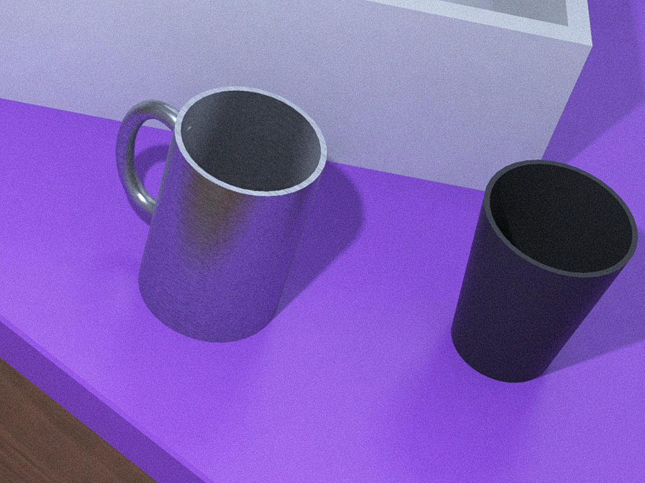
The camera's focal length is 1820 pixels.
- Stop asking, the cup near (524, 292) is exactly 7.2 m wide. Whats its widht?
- That 7.2 m doesn't fit this picture. I'd estimate 7.2 centimeters.
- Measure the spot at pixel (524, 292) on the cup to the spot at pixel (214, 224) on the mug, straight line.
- approx. 15.9 centimeters
